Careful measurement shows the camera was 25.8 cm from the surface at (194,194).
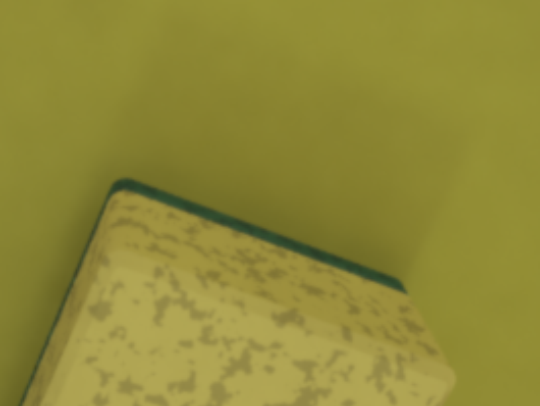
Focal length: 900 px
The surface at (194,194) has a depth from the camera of 25.8 cm.
